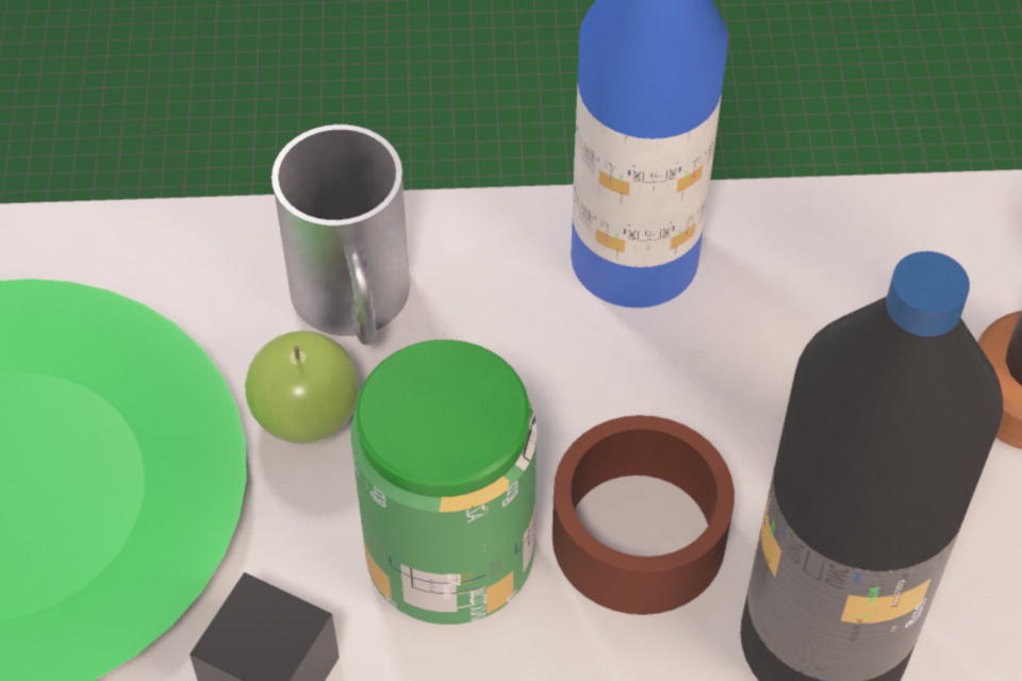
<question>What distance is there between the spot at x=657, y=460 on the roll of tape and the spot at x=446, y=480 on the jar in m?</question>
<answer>about 0.187 m</answer>
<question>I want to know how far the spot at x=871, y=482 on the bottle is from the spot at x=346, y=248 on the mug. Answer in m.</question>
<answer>about 0.357 m</answer>
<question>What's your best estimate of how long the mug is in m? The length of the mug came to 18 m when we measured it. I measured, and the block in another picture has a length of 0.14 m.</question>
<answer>That 18 m doesn't fit this picture. I'd estimate 0.122 m.</answer>
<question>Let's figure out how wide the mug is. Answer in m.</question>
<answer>about 0.068 m</answer>
